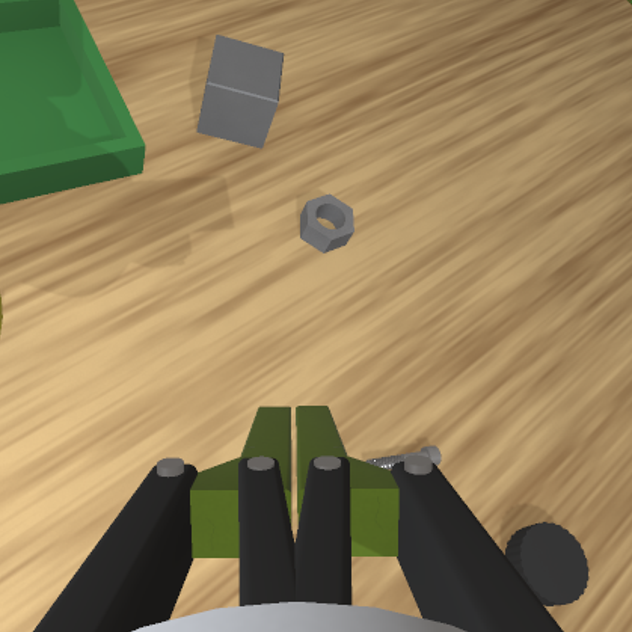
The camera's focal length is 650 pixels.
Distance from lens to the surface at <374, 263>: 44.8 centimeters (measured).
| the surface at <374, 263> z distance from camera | 44.8 centimeters |
